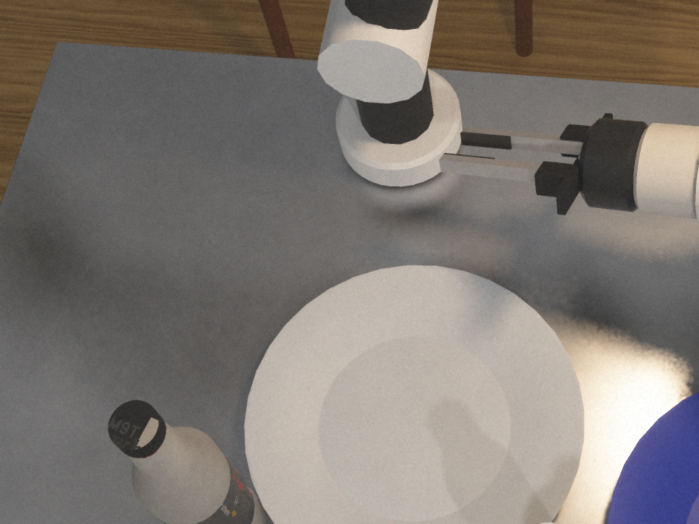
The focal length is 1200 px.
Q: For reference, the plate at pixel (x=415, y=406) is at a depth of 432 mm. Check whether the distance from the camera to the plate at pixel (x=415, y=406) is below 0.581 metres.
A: Yes.
